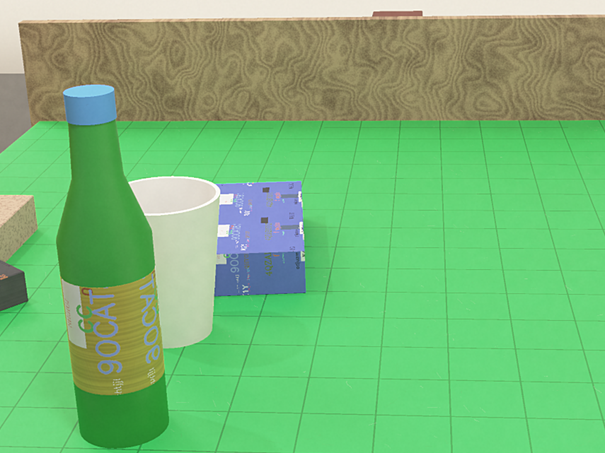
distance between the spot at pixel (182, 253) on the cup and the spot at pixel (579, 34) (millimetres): 750
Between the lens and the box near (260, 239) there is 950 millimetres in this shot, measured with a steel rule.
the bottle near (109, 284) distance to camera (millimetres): 680
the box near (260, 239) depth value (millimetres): 950
